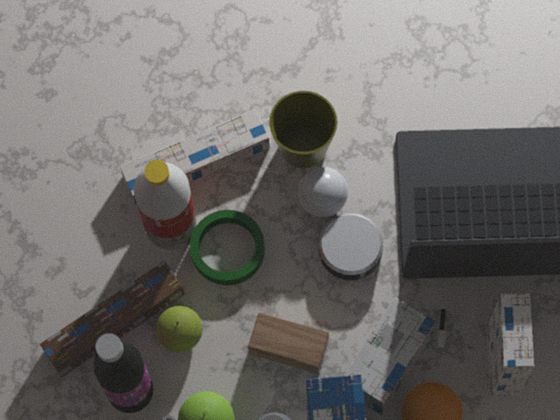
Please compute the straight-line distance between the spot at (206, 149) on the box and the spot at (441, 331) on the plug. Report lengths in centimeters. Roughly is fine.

40 cm.

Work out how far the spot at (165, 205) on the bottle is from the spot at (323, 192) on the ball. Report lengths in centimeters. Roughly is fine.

22 cm.

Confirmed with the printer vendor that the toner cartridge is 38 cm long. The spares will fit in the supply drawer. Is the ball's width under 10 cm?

Yes.

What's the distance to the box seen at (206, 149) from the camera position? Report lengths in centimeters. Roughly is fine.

217 cm.

